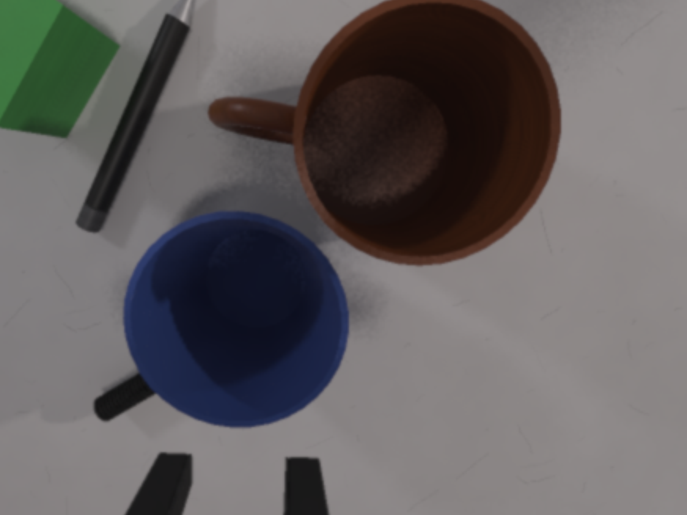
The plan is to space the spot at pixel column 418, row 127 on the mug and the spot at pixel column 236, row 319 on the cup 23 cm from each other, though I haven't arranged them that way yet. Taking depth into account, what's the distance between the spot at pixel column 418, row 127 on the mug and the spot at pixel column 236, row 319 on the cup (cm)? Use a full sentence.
In the real scene, the spot at pixel column 418, row 127 on the mug and the spot at pixel column 236, row 319 on the cup are separated by 14 cm, point to point.
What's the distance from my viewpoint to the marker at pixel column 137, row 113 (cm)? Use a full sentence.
The depth of the marker at pixel column 137, row 113 is 22 cm.
